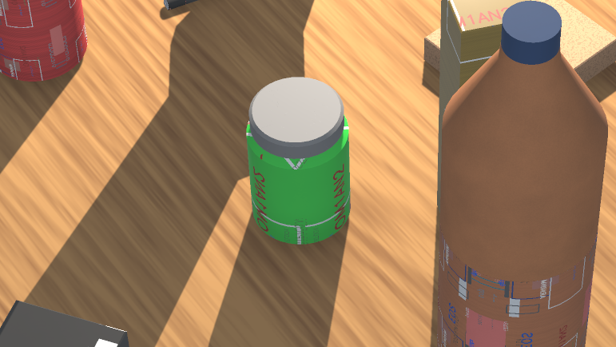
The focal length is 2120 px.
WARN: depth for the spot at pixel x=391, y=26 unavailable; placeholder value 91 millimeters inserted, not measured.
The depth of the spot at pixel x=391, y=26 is 1506 millimeters.
